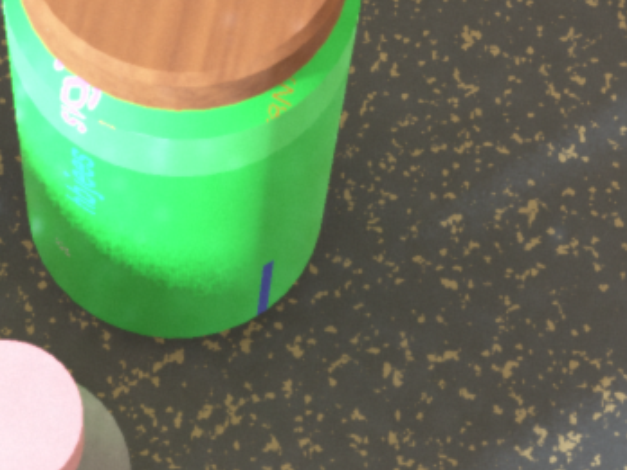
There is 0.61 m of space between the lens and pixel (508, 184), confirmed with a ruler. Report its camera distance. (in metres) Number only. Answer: 0.61
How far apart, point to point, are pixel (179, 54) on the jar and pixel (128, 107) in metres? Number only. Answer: 0.019
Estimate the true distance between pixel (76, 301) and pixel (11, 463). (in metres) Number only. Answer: 0.148
